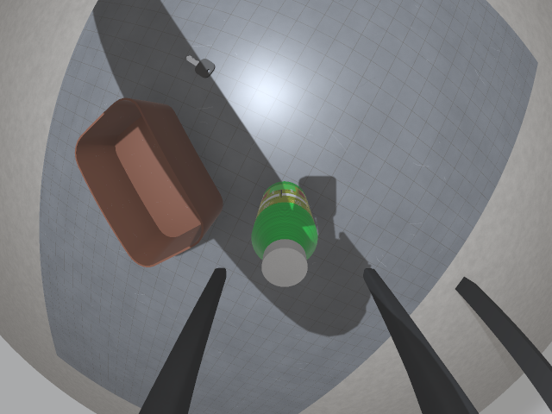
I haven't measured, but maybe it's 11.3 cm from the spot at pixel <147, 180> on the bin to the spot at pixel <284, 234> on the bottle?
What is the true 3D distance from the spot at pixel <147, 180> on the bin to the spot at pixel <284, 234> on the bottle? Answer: Approximately 21.5 cm.
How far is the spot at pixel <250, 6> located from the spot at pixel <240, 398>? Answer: Approximately 69.7 cm.
